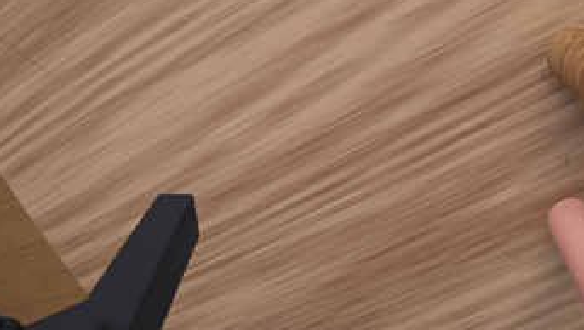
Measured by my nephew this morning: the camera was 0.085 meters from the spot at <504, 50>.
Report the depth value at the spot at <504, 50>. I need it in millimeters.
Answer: 85
